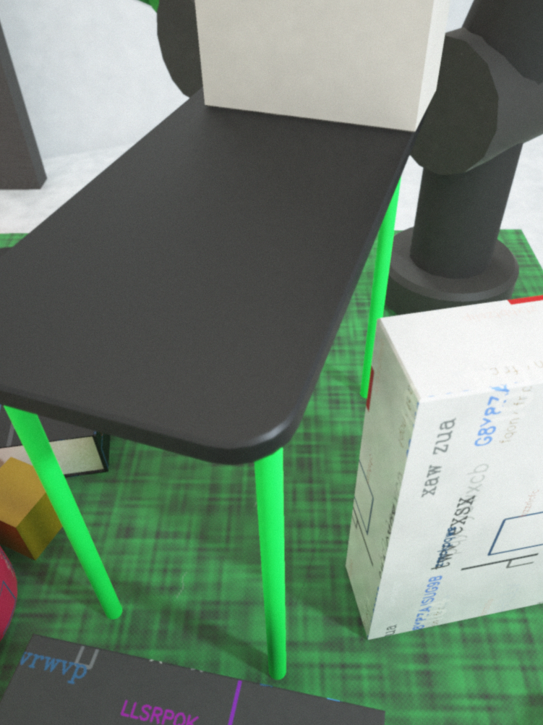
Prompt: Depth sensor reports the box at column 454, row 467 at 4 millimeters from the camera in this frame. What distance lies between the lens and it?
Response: About 198 millimeters, going by the photo. Is 4 millimeters a typo?

